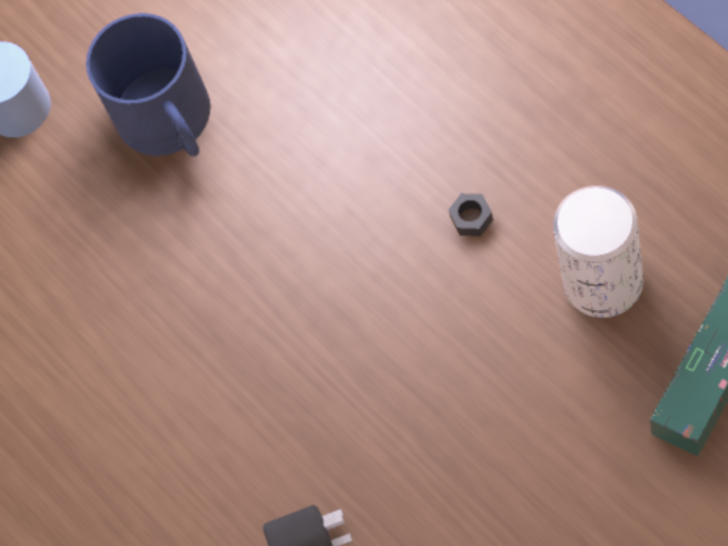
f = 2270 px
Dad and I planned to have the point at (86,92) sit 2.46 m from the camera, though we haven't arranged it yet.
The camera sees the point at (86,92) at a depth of 2.04 m.
